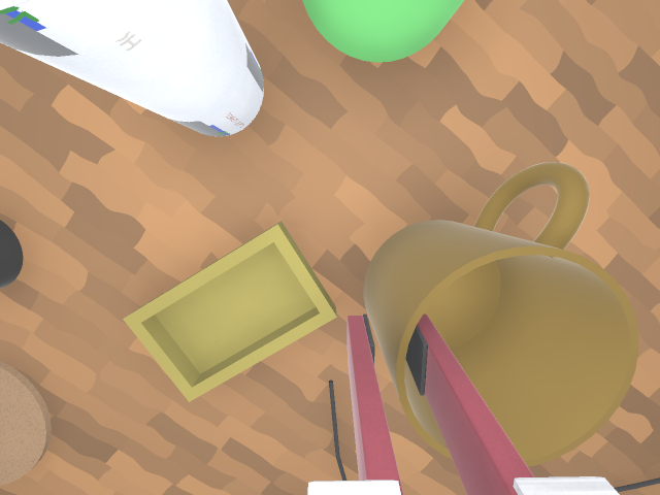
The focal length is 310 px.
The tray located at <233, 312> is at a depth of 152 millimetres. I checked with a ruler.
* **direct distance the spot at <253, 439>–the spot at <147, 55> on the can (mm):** 180
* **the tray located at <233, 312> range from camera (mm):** 152
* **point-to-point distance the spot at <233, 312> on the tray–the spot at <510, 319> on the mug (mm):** 132
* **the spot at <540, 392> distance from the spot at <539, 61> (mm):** 138
